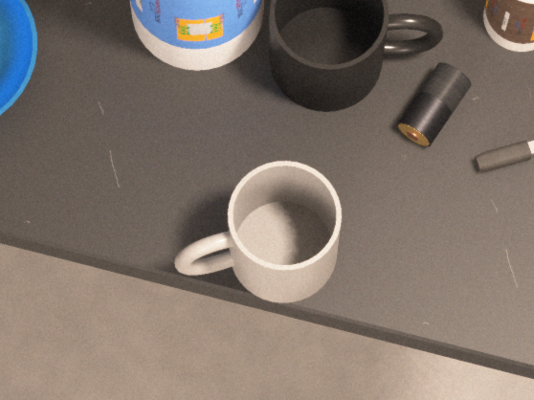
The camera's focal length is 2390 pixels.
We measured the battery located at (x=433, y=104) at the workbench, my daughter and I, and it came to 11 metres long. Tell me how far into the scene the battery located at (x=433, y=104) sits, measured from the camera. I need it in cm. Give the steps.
11 metres can't be right, so I'll go by the picture.
True size ≈ 5.5 cm
Edge pixels: (410, 139), (458, 69)
Size in pixels = √((458 − 410)² + (139 − 69)²) = 85 px
Depth = focal length × true size ÷ size in pixels = 2390 × 5.5 ÷ 85 = 154.6 cm
